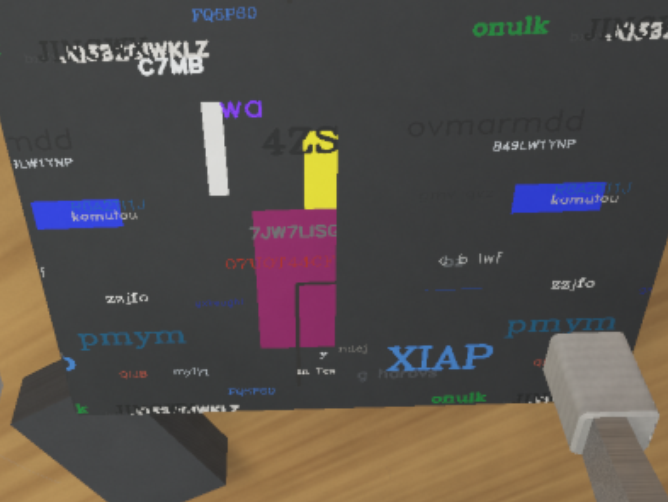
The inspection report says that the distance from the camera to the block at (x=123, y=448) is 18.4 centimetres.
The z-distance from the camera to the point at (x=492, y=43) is 11.8 centimetres.
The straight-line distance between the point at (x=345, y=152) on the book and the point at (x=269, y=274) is 2.5 centimetres.
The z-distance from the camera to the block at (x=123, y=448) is 18.4 centimetres.
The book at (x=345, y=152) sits 12.7 centimetres from the camera.
